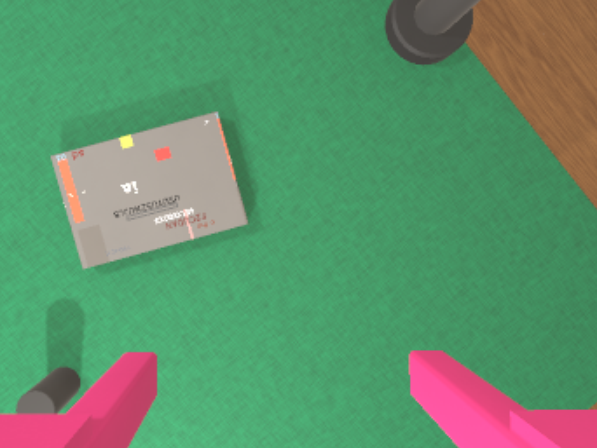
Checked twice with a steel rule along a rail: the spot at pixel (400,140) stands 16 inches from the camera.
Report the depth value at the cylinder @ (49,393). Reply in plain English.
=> Depth: 12 inches.
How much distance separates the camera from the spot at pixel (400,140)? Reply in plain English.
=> It's 16 inches, as stated.
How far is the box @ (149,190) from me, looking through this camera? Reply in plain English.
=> 13 inches from the camera.
